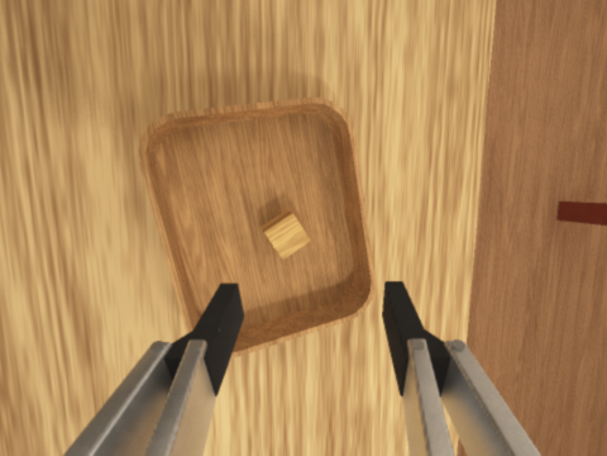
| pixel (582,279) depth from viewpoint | 160.8 centimetres |
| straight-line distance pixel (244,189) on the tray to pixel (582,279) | 209.7 centimetres |
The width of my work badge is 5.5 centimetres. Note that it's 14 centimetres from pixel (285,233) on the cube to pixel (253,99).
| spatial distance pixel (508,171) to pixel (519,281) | 56.7 centimetres |
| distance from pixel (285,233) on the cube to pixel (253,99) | 14 centimetres |
